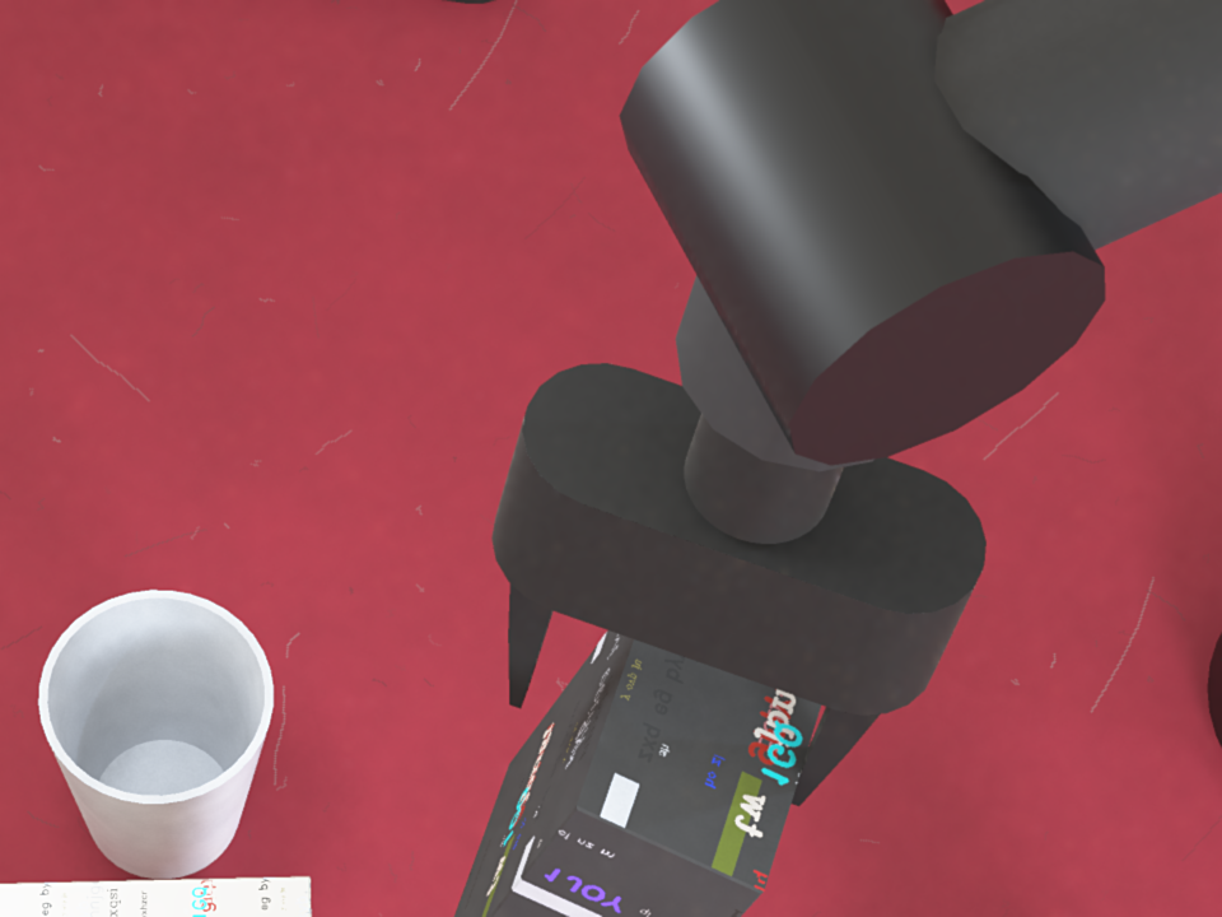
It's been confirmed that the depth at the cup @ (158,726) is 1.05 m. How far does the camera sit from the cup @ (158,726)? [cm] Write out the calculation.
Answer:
Distance = 105.0 cm (from the question)
Answer: 105.0 cm
